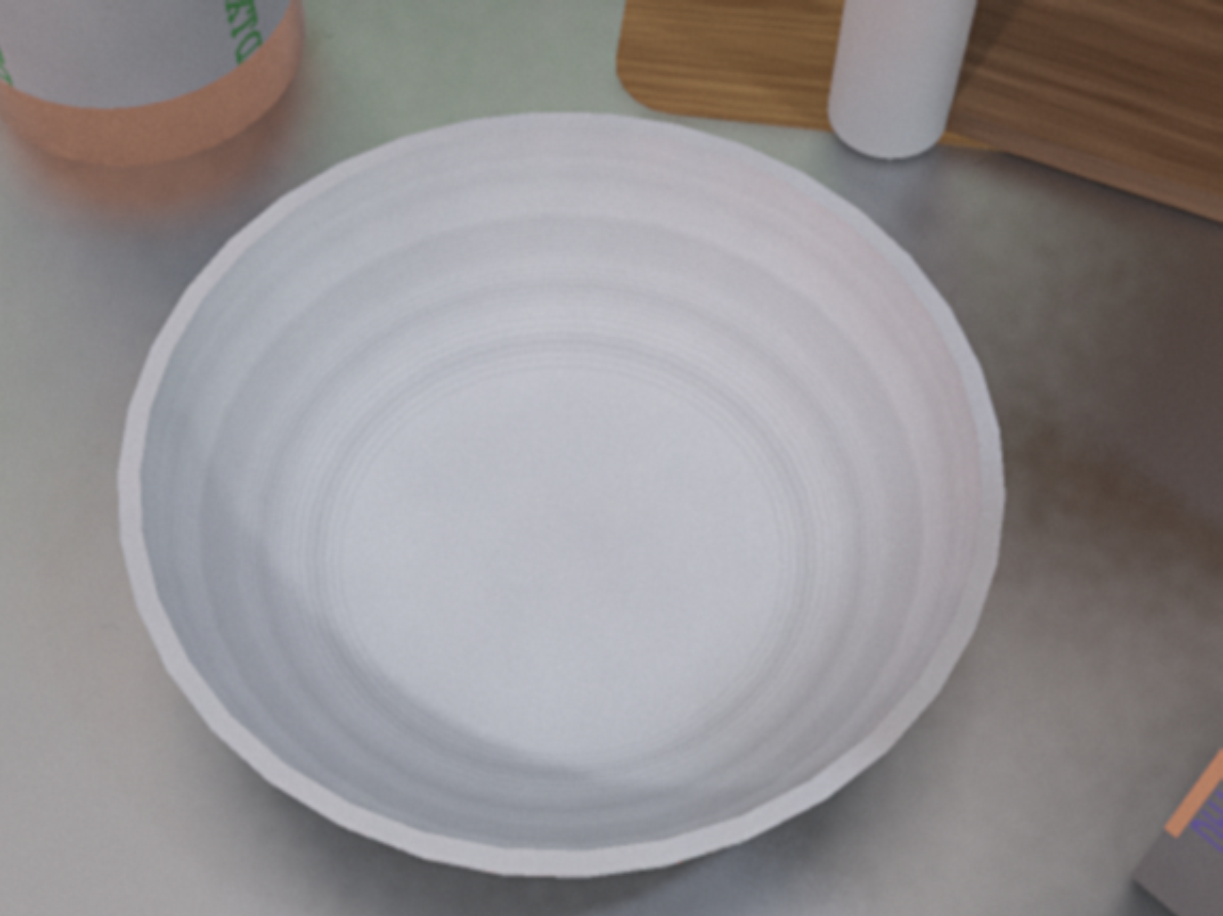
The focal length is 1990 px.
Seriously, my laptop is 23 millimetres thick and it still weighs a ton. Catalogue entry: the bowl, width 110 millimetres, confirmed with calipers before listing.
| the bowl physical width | 110 millimetres. |
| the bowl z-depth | 278 millimetres. |
